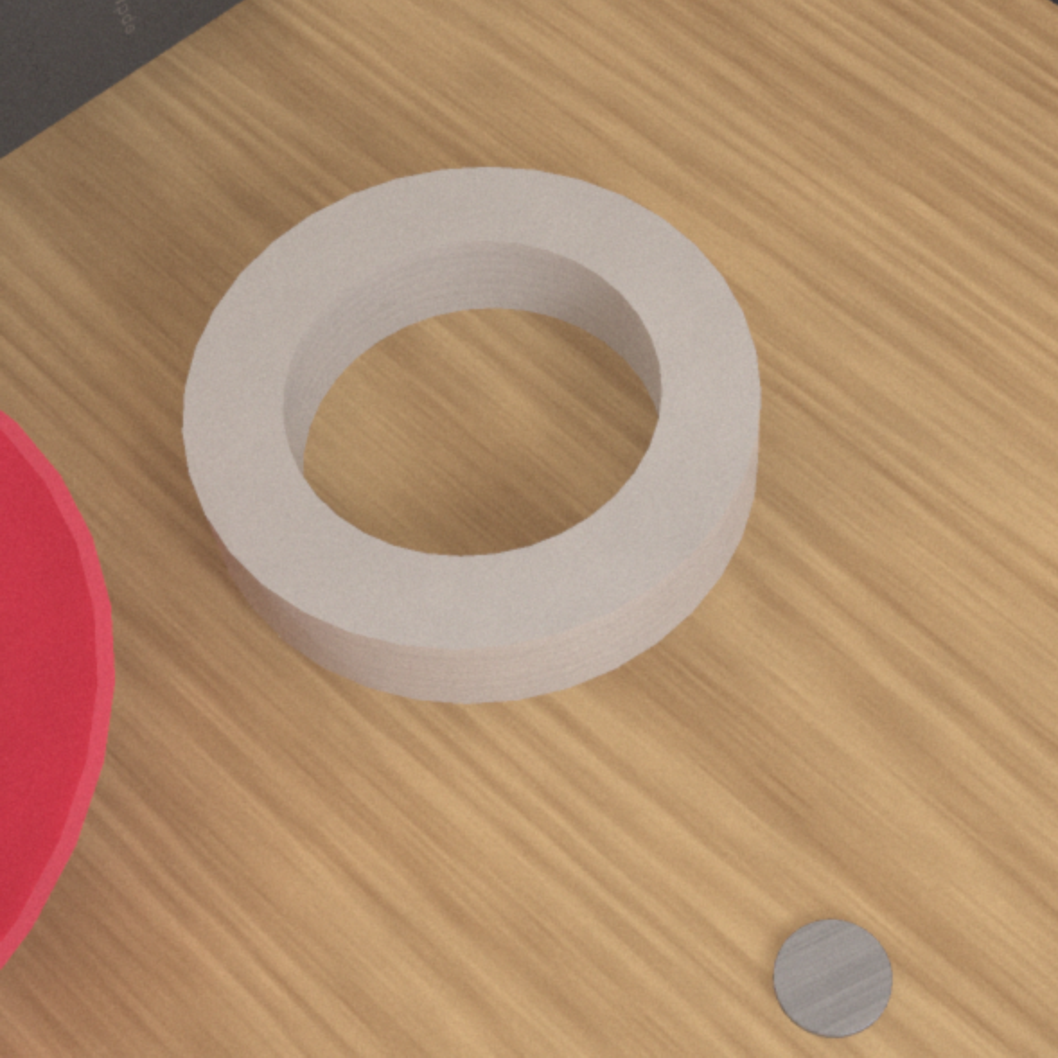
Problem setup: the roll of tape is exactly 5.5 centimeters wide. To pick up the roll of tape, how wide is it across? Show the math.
True size = 5.5 cm (from the question)
Answer: 5.5 cm
